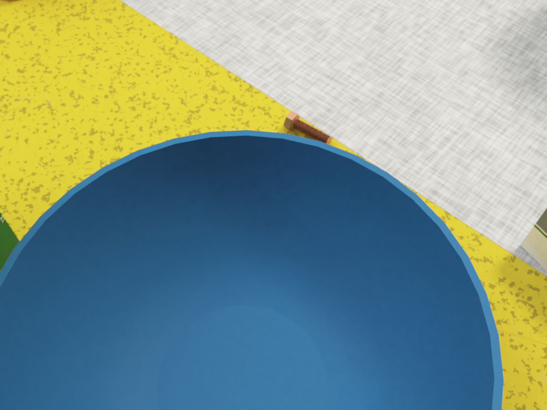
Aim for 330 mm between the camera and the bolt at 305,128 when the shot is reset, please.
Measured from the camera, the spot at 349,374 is 260 mm away.
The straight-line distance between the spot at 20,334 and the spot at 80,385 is 34 mm.
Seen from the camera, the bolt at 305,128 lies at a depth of 333 mm.
